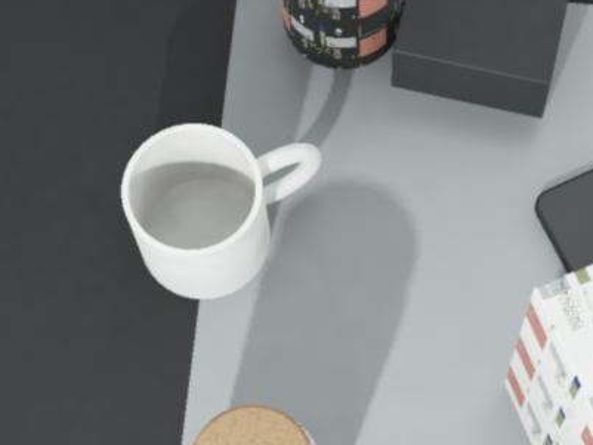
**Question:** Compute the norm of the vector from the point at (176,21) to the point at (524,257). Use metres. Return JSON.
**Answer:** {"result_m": 0.247}

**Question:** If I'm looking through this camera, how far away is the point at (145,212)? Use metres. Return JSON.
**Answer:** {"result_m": 1.018}

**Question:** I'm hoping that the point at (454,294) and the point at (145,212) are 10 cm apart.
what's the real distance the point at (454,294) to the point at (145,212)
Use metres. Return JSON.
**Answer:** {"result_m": 0.178}

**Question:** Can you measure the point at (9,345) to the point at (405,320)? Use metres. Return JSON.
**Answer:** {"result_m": 0.218}

